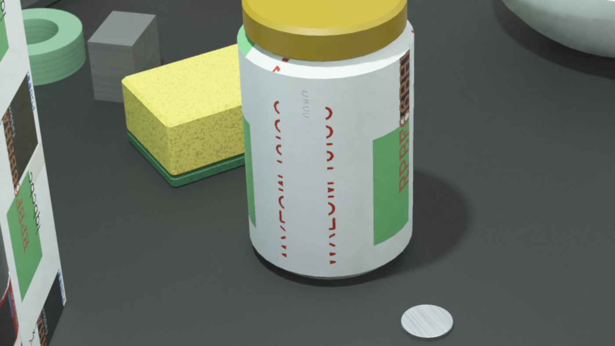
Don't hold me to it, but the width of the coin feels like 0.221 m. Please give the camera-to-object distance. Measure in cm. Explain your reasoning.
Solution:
Real size ≈ 2.2 cm
Edges: (401, 322), (452, 322)
Size in the image = 452 - 401 = 51 px
Focal length ≈ 1460 px
Depth = focal length * real size / size in the image = 1460 * 2.2 / 51 = 63.0 cm
